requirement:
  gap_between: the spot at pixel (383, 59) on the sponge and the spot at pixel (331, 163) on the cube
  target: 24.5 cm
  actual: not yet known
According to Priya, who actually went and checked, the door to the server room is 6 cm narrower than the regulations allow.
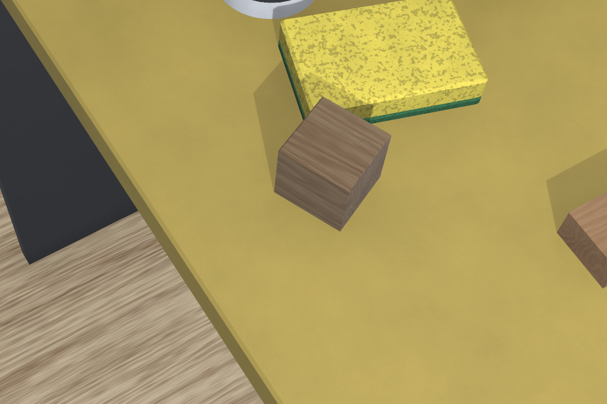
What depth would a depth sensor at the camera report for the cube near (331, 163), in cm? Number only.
52.3
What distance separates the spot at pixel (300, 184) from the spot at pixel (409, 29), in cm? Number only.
13
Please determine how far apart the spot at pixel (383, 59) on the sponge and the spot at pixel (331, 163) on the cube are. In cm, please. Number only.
9.5
